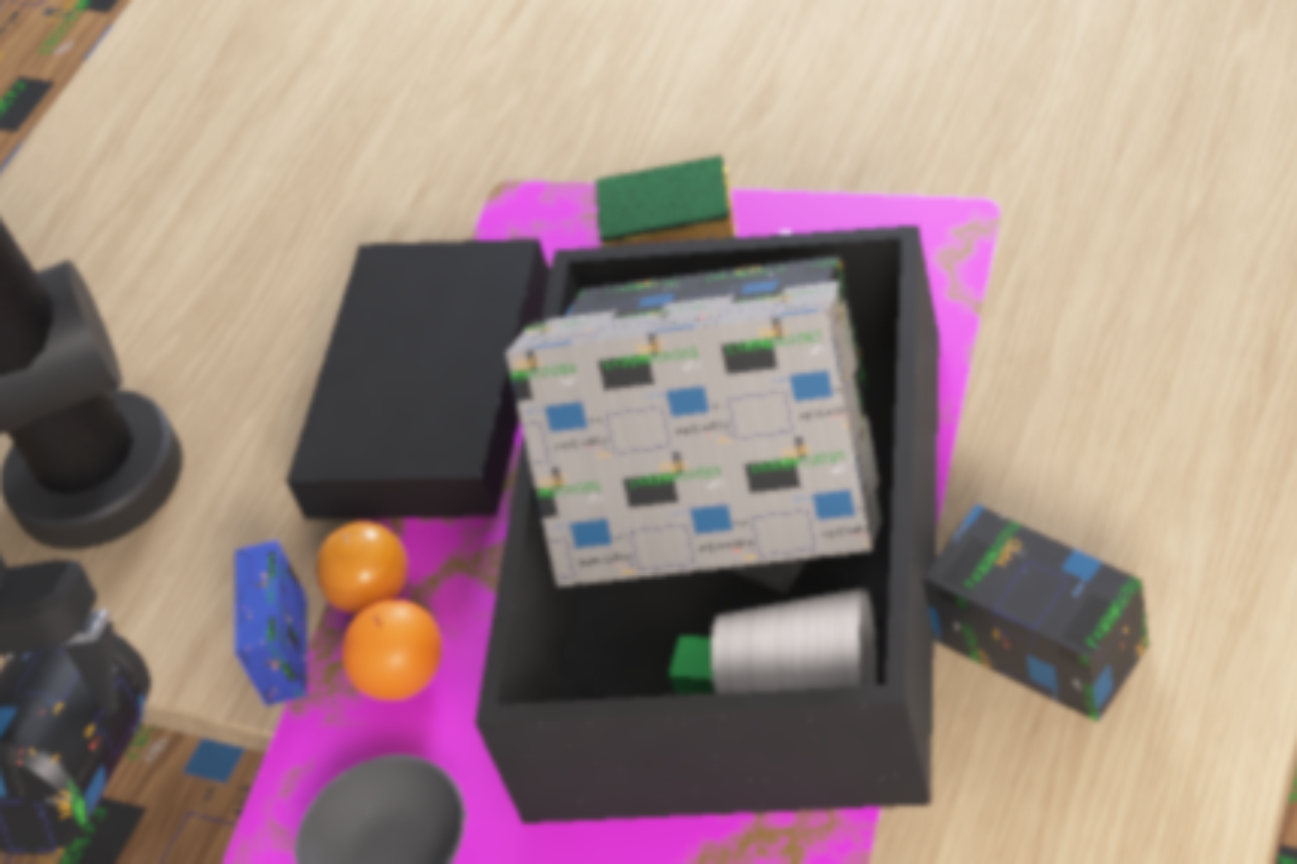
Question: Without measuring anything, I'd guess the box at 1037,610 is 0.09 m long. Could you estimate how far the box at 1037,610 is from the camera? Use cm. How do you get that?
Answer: Actual span ≈ 14.2 cm
Edge pixels: (938, 560), (1138, 660)
Apparent span = √((1138 − 938)² + (660 − 560)²) = 224 px
Focal length ≈ 2470 px
Distance from the camera = focal length × actual span ÷ apparent span = 2470 × 14.2 ÷ 224 = 156.6 cm
